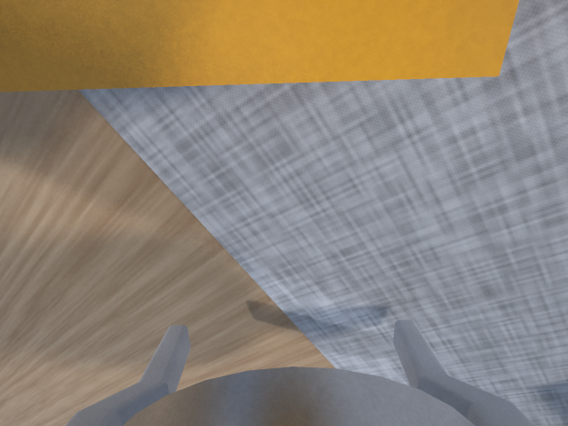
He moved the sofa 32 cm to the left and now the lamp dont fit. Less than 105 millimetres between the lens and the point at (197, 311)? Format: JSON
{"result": false}

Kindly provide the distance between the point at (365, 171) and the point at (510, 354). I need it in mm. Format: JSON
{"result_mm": 98}

